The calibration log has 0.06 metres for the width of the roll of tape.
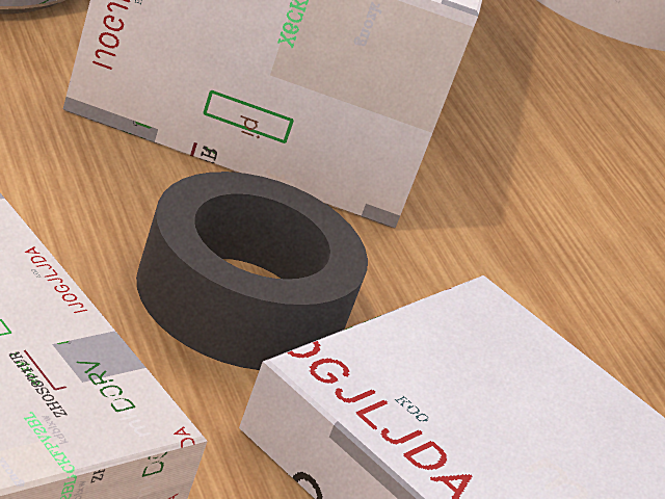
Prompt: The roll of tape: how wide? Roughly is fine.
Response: 0.06 metres

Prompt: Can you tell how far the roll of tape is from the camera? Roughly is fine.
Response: 0.53 metres

